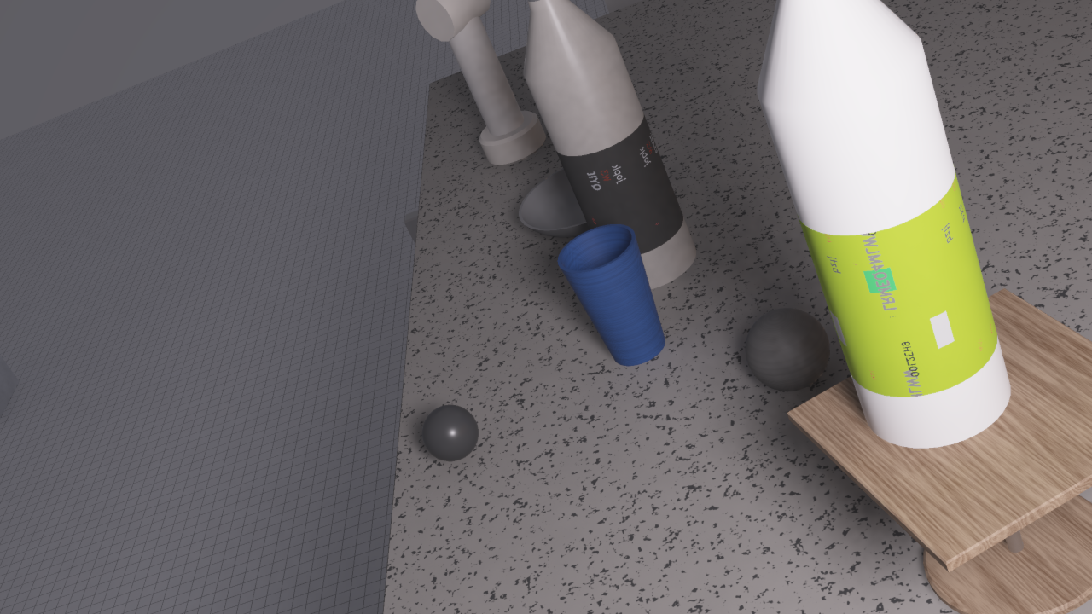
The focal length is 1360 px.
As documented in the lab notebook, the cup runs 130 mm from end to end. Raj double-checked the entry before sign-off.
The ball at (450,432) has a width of 49 mm.
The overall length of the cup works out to 130 mm.
